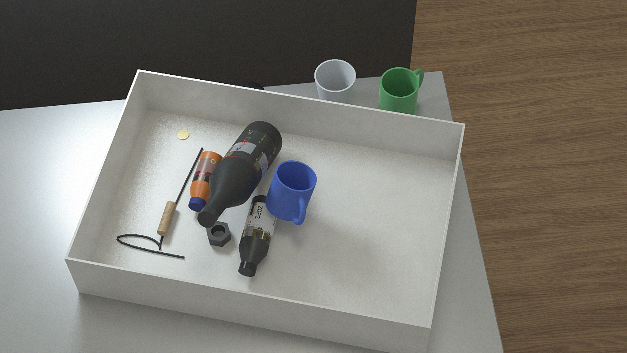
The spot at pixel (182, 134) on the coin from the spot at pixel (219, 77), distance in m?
0.55 metres.

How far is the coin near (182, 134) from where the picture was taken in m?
2 metres.

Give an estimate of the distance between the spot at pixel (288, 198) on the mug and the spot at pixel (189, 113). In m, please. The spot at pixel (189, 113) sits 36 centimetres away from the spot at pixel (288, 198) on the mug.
0.36 metres.

